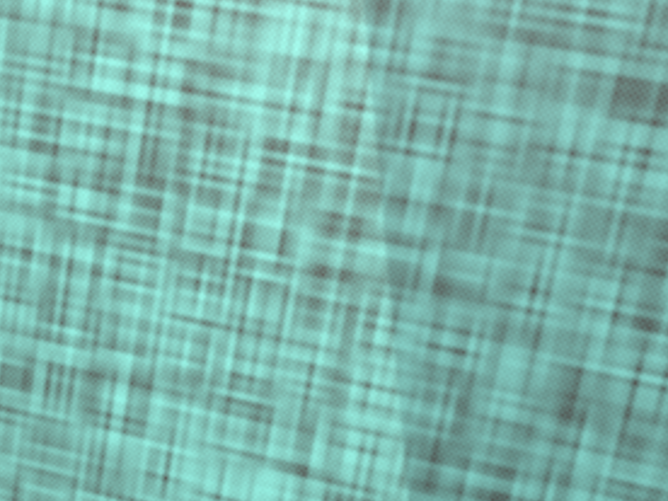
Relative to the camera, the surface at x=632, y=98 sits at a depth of 18 cm.
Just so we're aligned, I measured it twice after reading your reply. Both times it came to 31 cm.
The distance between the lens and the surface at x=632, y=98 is 31 cm.
